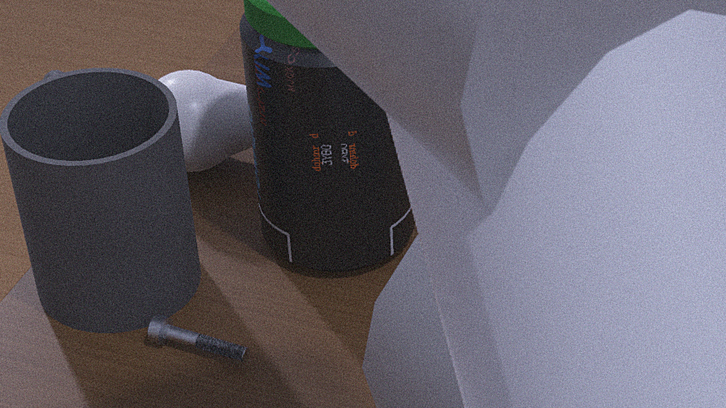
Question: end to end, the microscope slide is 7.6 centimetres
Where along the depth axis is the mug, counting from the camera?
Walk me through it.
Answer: Physical size ≈ 10.4 cm
Opposite edges: (81, 69), (119, 331)
Size in pixels = √((119 − 81)² + (331 − 69)²) = 265 px
Focal length ≈ 1600 px
Depth = focal length × physical size ÷ size in pixels = 1600 × 10.4 ÷ 265 = 62.8 cm
